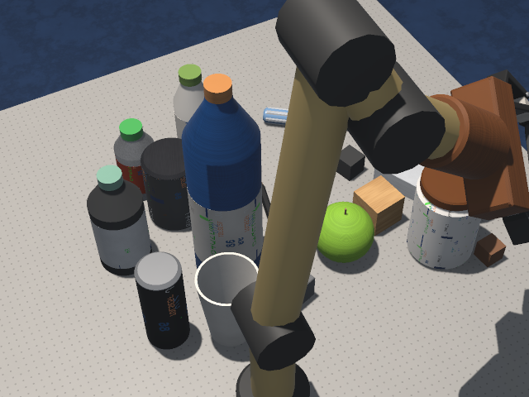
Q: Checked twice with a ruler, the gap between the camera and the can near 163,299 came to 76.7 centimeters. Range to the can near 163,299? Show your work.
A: Depth ≈ 76.7 cm (given)
Answer: 76.7 cm
